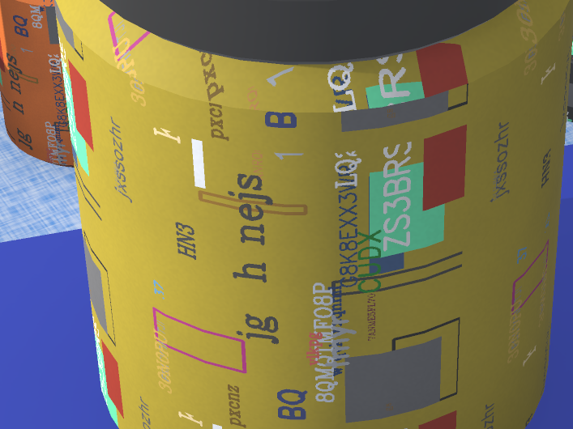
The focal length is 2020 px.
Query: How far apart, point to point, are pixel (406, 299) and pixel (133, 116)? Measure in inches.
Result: About 2.2 inches
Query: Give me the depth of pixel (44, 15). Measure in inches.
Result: About 35.6 inches
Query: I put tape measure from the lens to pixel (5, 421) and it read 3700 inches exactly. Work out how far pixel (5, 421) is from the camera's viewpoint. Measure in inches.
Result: I think there's been a mix-up: it looks like 15.6 inches, not 3700 inches.
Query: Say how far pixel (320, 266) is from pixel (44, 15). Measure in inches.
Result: About 23.4 inches
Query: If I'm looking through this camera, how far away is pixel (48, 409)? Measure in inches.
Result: About 15.7 inches
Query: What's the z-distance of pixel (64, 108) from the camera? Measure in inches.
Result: About 36.9 inches
